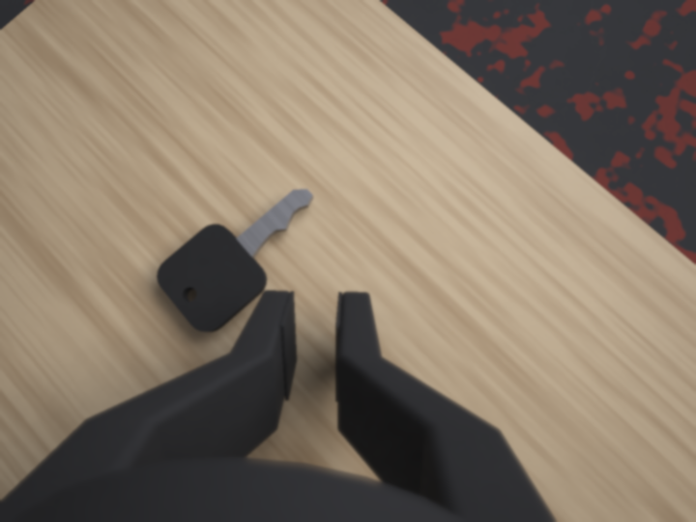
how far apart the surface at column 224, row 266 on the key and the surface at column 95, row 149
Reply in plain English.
Estimated: 5.6 cm.
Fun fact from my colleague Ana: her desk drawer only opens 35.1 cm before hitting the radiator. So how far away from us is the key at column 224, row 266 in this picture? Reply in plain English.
12.7 cm or so.
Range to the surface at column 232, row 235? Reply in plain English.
12.9 cm from the camera.
